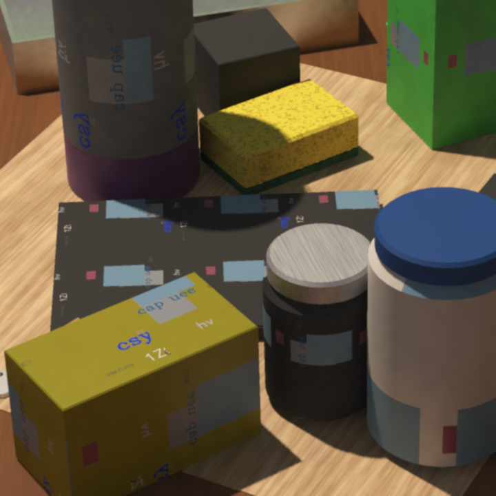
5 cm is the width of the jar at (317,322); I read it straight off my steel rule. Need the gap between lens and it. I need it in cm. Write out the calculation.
True span ~ 5.0 cm (as stated)
Edges: (263, 321), (367, 323)
Apparent span = sqrt((367 - 263)**2 + (323 - 321)**2) = 104 px
Focal length ~ 2210 px
Distance = focal length * true span / apparent span = 2210 * 5.0 / 104 = 106.2 cm
